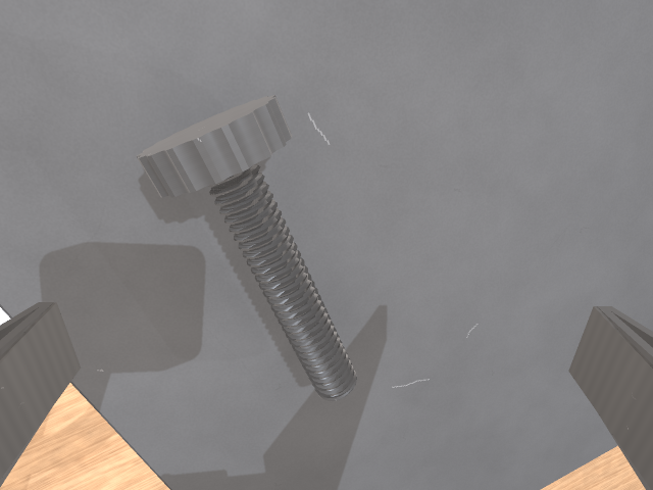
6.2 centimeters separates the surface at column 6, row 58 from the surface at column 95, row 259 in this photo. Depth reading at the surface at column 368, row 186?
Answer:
Approximately 15.3 centimeters
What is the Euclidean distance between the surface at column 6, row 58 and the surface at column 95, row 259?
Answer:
6.2 centimeters
